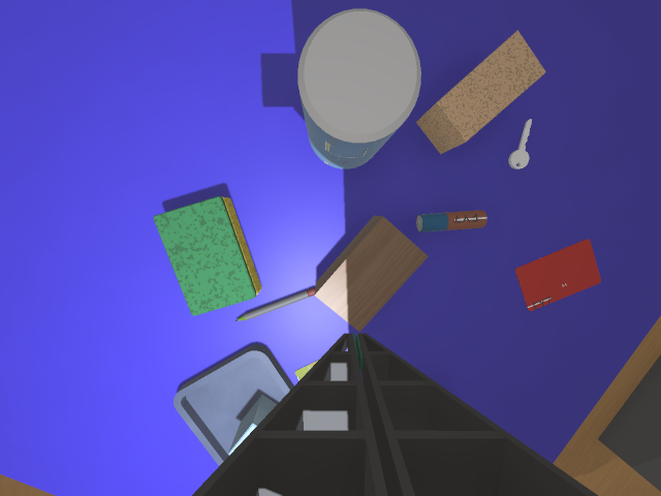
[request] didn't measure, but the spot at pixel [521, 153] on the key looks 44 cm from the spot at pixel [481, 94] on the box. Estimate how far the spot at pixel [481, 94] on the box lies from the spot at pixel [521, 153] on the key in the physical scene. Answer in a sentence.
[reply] Measured in 3D, the distance from the spot at pixel [521, 153] on the key to the spot at pixel [481, 94] on the box is 9 cm.
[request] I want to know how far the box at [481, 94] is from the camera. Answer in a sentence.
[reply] The range from the camera to the box at [481, 94] is 21 cm.
